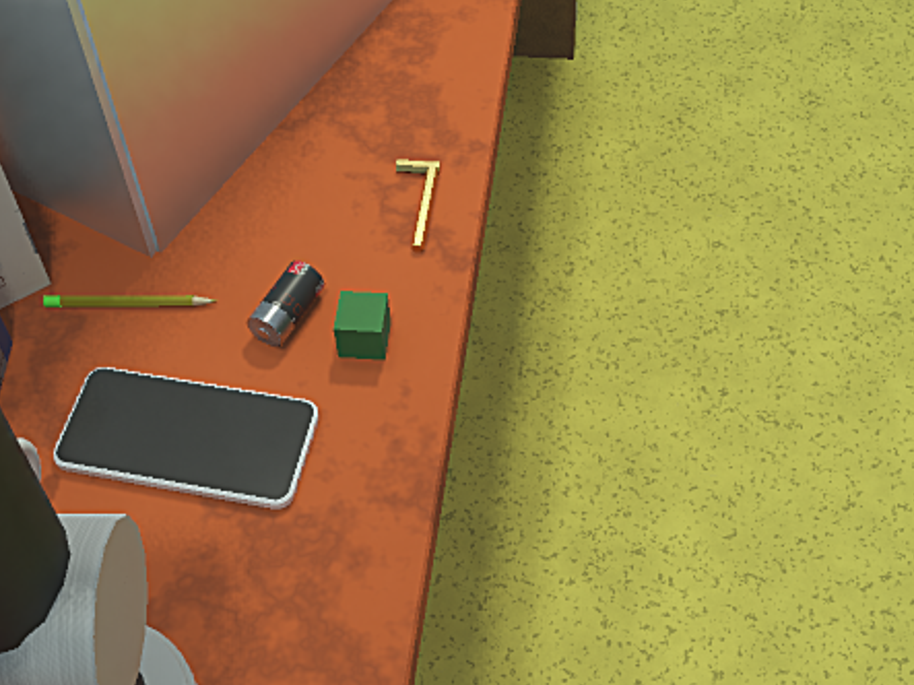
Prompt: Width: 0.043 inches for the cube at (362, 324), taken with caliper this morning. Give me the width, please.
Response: It looks closer to 1.3 inches, so I'd double-check that 0.043 inches.

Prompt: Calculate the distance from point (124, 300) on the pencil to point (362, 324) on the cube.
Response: approximately 6.4 inches

